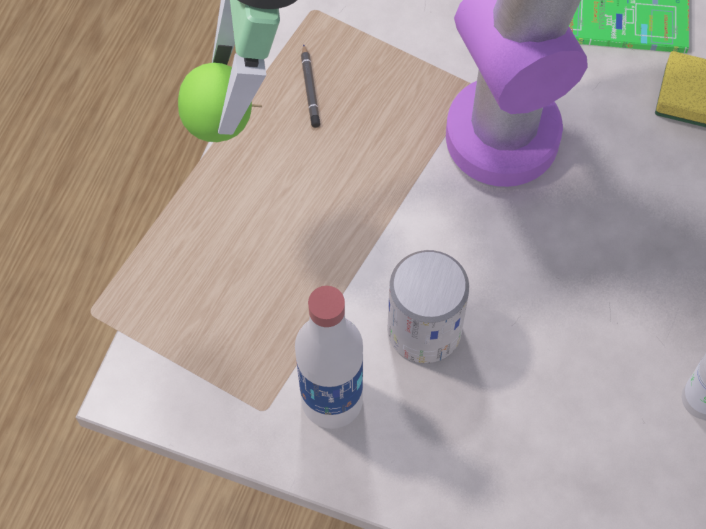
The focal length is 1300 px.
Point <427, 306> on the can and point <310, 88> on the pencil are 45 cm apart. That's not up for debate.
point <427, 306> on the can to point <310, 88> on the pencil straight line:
45 cm
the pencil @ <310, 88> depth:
187.3 cm
